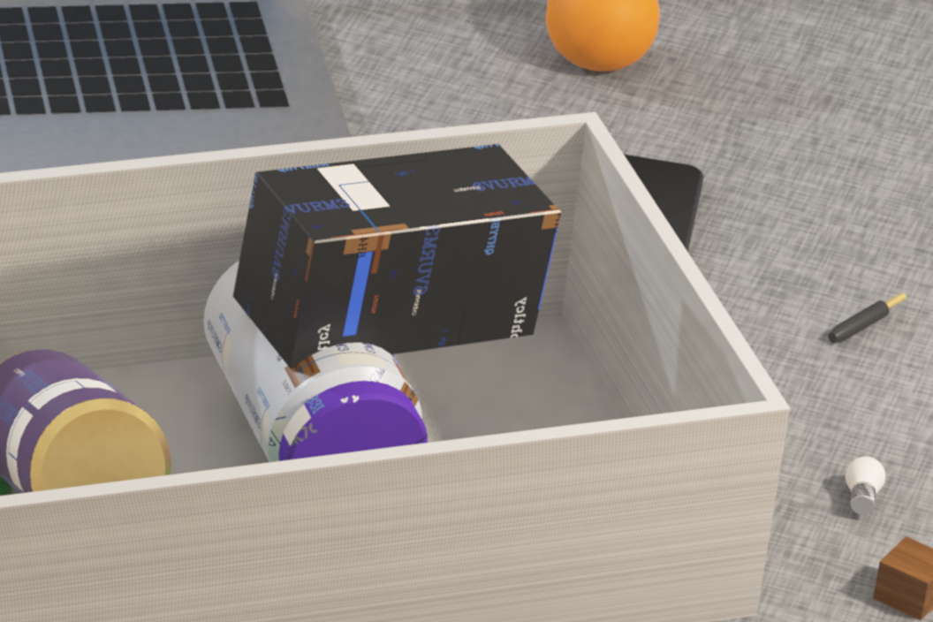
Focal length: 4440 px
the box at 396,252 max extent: 0.15 metres
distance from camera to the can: 1.99 metres
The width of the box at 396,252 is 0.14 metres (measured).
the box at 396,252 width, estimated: 0.14 metres
